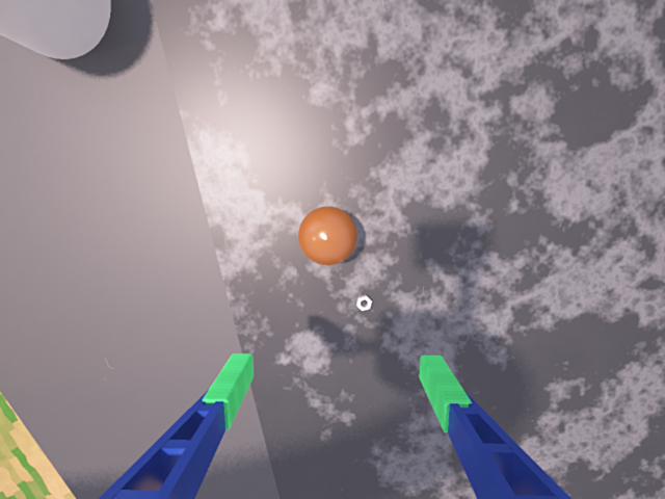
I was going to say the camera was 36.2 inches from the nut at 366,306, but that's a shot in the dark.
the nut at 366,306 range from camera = 9 inches
